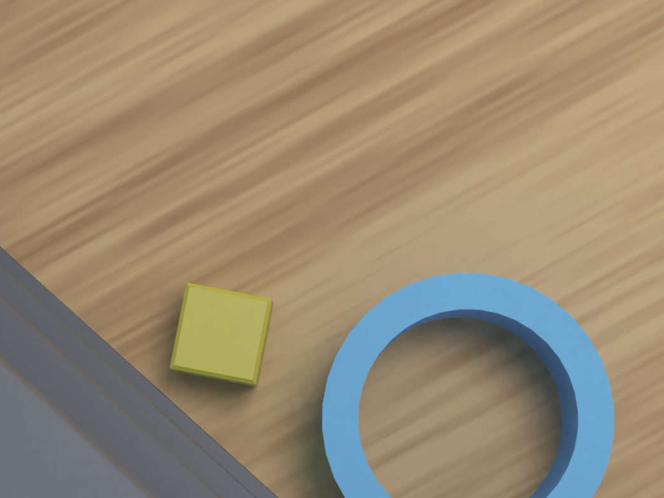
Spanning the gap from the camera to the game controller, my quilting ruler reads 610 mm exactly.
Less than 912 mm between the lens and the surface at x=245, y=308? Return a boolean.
True
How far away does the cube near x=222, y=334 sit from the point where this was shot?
The cube near x=222, y=334 sits about 757 mm away.
